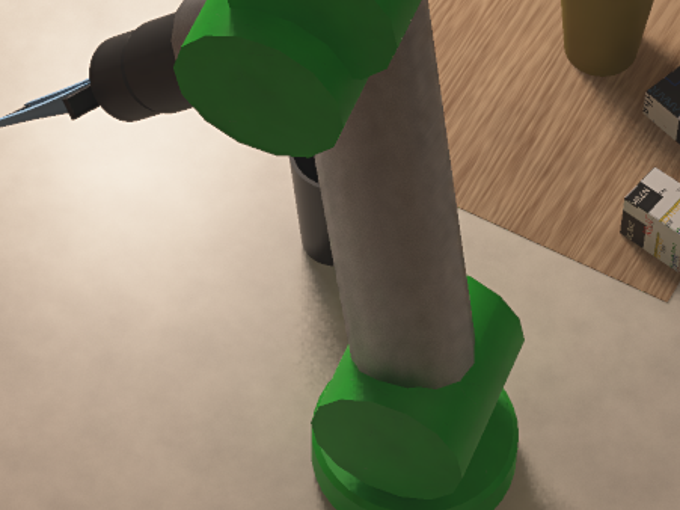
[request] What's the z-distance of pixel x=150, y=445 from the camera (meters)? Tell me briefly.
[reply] Around 2.77 meters.
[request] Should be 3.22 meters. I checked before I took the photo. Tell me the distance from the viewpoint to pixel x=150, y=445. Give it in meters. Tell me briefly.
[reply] 3.22 meters from the camera.
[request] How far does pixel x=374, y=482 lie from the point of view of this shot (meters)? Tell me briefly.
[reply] The camera is 3.14 meters from pixel x=374, y=482.
